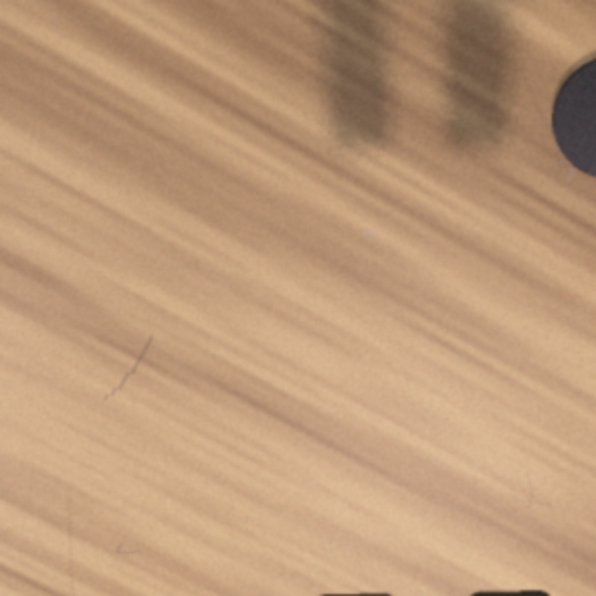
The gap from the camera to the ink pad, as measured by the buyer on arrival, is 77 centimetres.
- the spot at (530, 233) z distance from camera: 16 centimetres
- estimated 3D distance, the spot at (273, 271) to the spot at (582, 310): 5 centimetres
